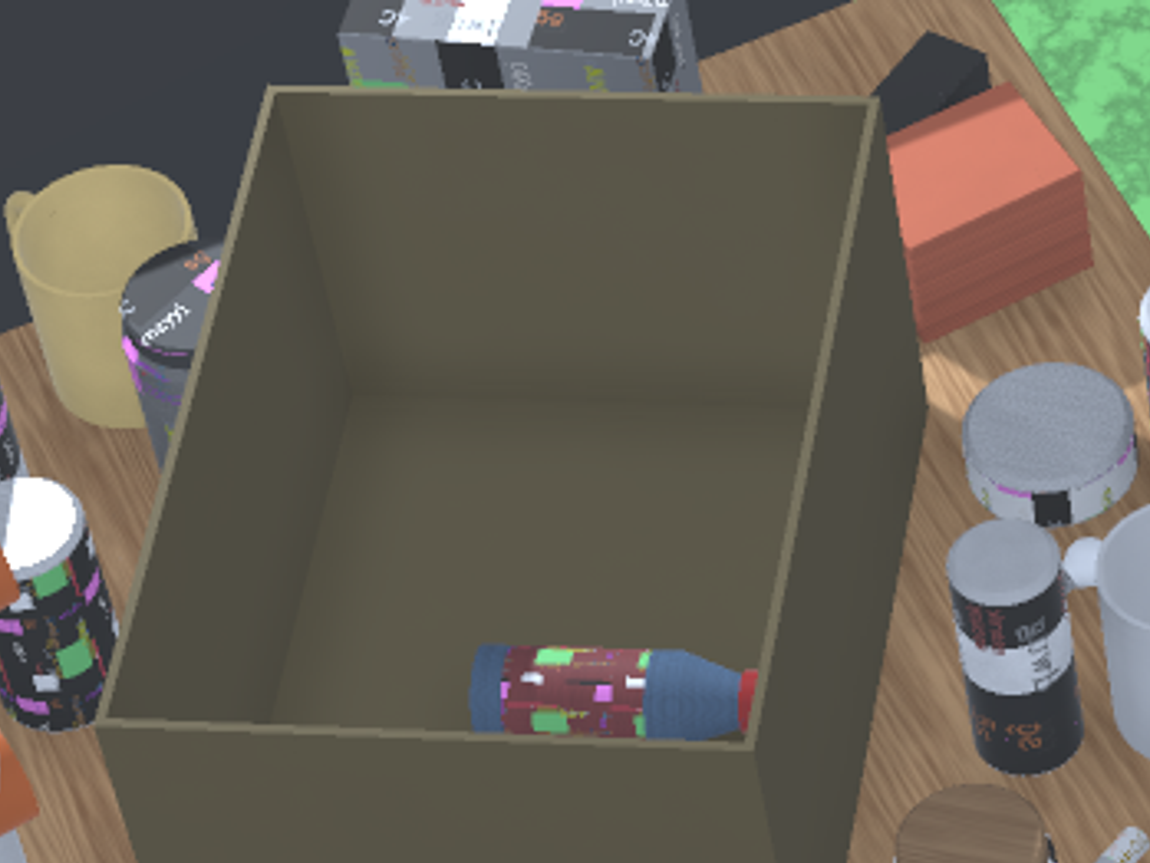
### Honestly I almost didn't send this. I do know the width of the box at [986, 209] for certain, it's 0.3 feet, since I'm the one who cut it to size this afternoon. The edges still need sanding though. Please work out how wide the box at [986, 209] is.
The true width of the box at [986, 209] is 0.3 feet.

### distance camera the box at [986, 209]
The camera depth at the box at [986, 209] is 10.5 feet.

